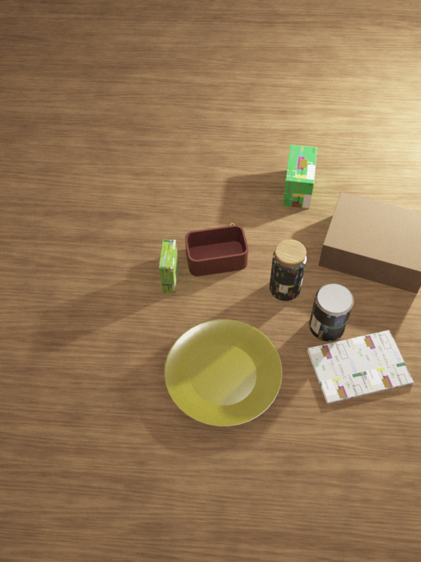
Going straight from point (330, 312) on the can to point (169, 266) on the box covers 34 centimeters.
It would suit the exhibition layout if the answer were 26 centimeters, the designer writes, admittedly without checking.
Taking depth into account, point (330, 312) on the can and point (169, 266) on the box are 34 centimeters apart.
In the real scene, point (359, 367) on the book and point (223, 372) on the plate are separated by 27 centimeters, point to point.
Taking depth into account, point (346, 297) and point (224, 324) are 25 centimeters apart.
